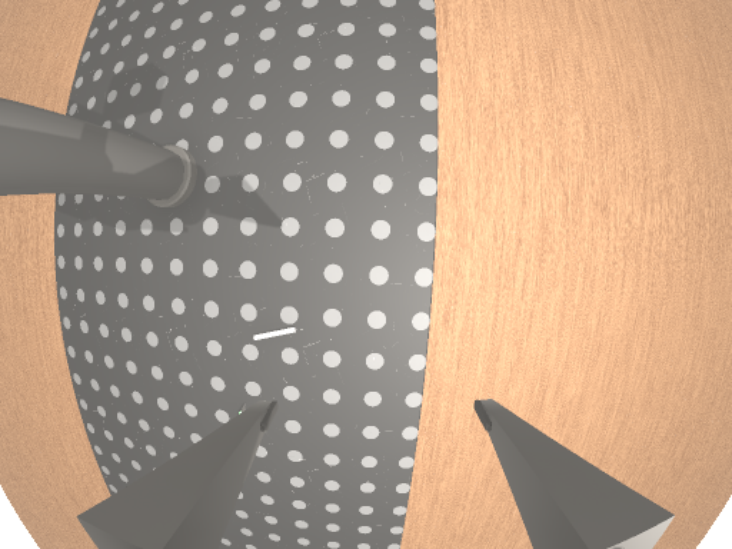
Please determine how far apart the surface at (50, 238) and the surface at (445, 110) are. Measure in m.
2.127m

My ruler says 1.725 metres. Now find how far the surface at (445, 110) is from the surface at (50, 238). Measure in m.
1.725m

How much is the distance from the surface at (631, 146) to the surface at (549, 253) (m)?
0.596m

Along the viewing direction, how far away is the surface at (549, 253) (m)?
0.988m

